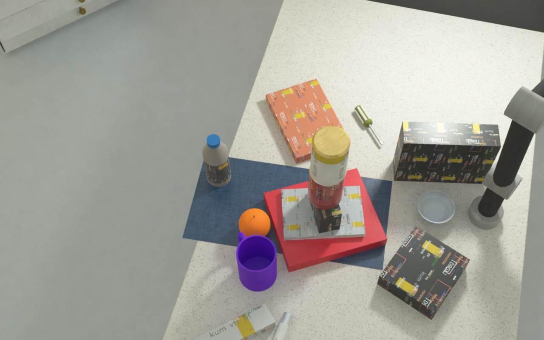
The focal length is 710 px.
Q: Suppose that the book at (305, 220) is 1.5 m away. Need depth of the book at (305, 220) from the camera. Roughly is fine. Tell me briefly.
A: The depth is 1.5 m.
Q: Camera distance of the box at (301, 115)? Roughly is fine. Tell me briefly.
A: The camera is 1.7 m from the box at (301, 115).
